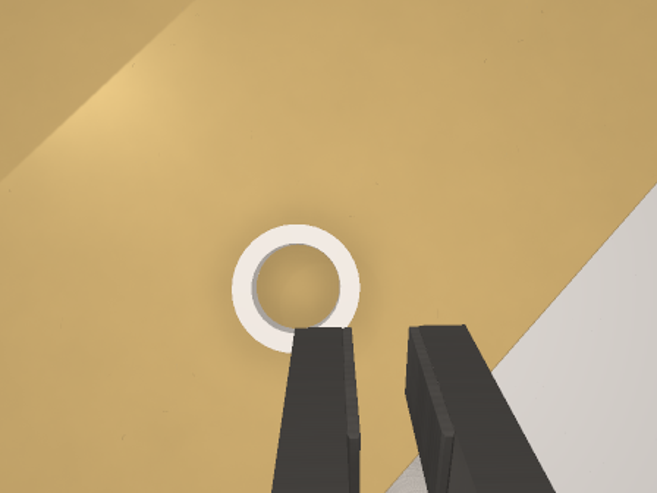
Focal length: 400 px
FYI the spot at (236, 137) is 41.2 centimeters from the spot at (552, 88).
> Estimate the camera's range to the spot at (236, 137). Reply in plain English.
Measured from the camera, the spot at (236, 137) is 49.9 centimeters away.
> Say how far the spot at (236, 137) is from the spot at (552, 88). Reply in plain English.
Taking depth into account, the spot at (236, 137) and the spot at (552, 88) are 41.2 centimeters apart.
